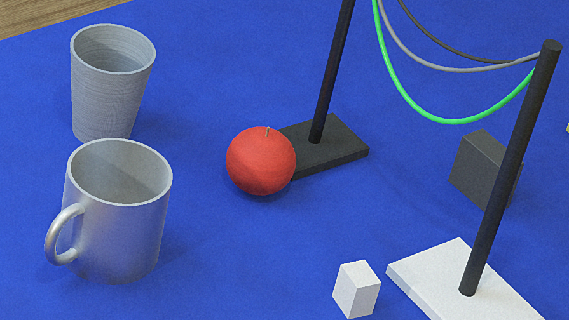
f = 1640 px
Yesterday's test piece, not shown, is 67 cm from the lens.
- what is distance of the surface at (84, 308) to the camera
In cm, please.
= 142
